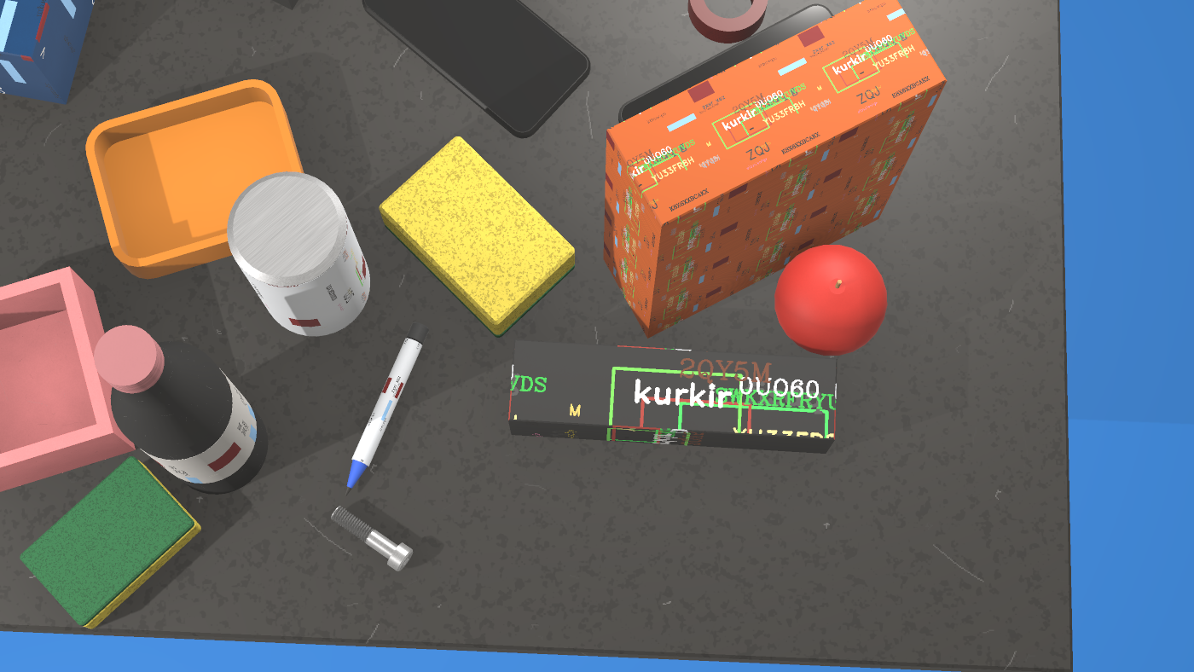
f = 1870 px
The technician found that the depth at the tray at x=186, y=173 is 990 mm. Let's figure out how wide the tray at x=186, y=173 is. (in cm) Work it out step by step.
Distance from the camera ≈ 99.0 cm (given)
Opposite edges: (100, 208), (297, 150)
Size in pixels = sqrt((297 - 100)^2 + (208 - 150)^2) = 205 px
Physical size = distance from the camera * size in pixels / focal length = 99.0 * 205 / 1870 = 10.9 cm
